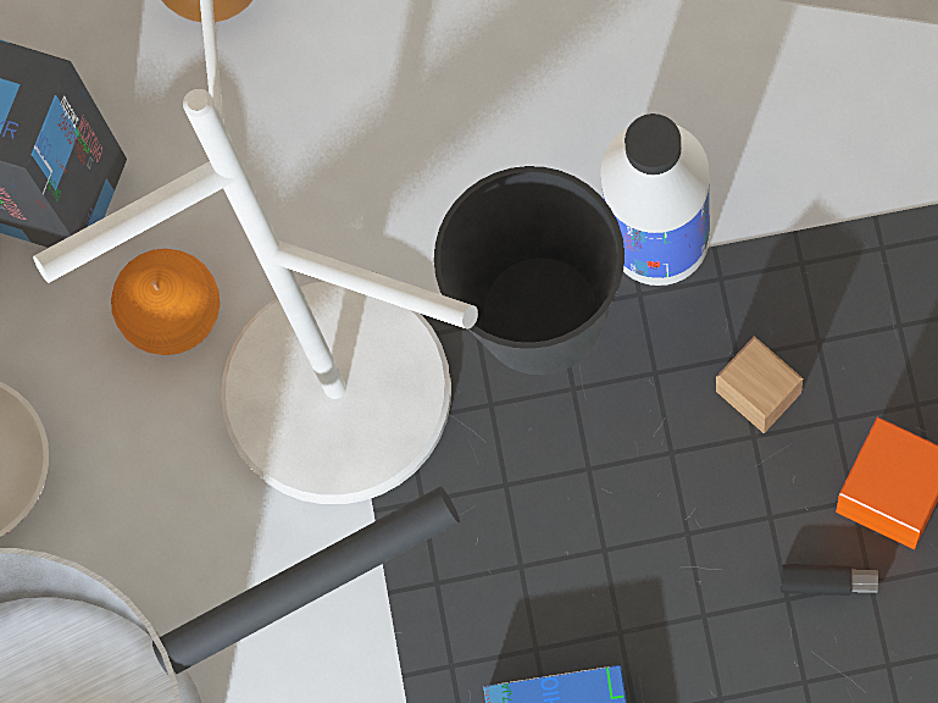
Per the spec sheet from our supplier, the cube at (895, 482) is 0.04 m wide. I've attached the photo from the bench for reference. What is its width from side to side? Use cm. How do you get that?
True size = 4.0 cm (from the question)
So the width is 4.0 cm.
